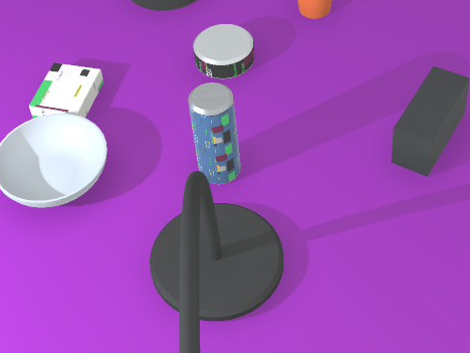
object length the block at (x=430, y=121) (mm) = 135
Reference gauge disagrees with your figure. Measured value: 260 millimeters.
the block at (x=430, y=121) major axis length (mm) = 260
